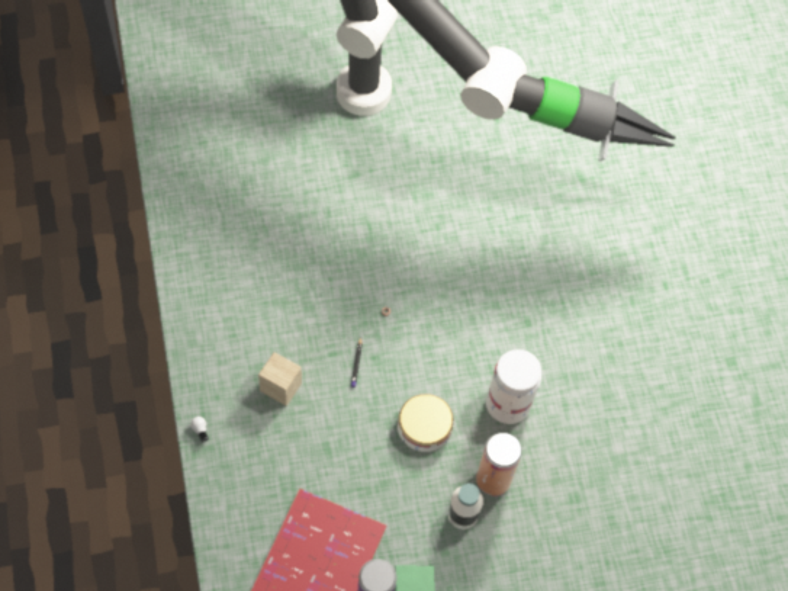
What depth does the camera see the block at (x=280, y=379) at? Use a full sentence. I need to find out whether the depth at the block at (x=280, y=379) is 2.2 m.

Seen from the camera, the block at (x=280, y=379) lies at a depth of 2.1 m.

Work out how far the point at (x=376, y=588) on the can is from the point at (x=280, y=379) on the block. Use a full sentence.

A straight line from the point at (x=376, y=588) on the can to the point at (x=280, y=379) on the block would be 0.4 m long.

